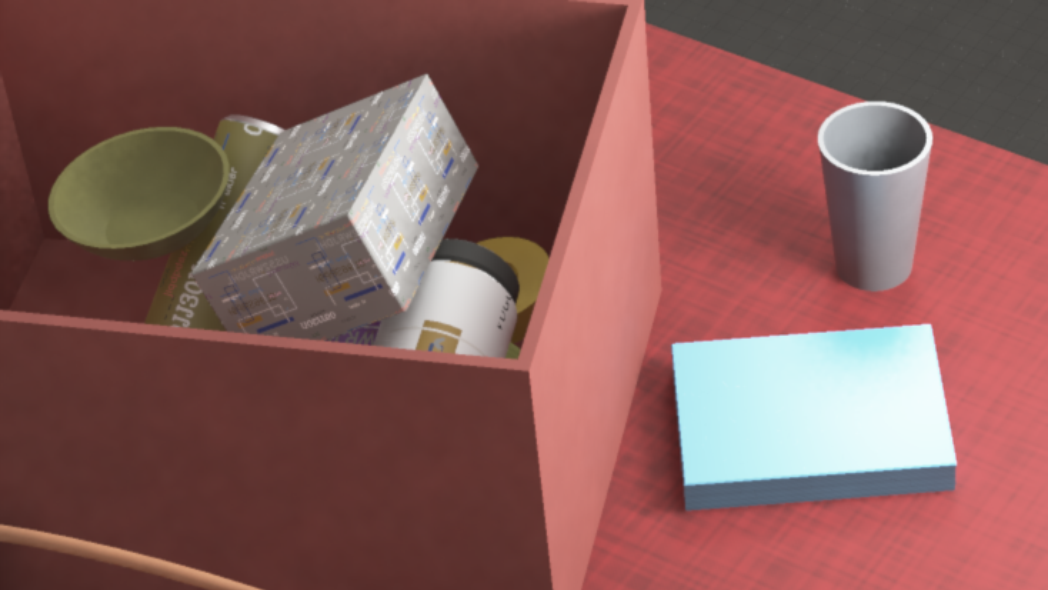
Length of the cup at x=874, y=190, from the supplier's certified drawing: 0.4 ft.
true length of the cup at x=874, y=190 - 0.4 ft
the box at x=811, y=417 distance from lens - 5.8 ft
